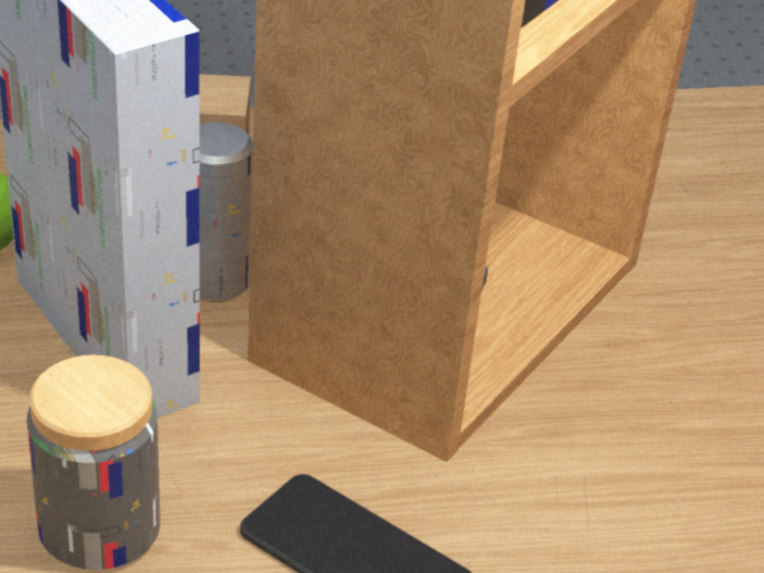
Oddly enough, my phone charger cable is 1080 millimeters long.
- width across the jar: 78 millimeters
